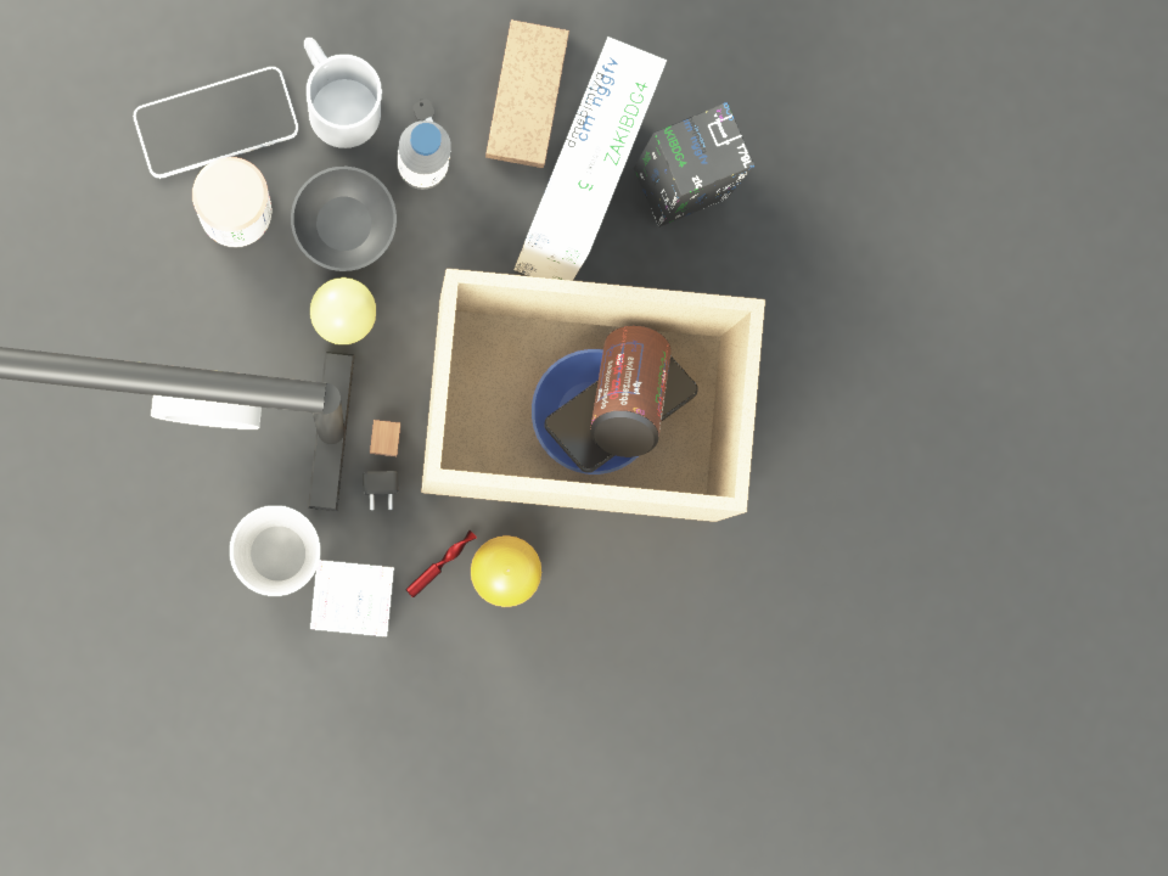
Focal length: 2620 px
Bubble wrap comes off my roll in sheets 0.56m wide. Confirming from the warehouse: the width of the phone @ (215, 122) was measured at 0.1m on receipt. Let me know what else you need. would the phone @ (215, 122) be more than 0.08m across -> Yes.
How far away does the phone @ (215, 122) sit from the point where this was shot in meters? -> The camera is 3.56m from the phone @ (215, 122).
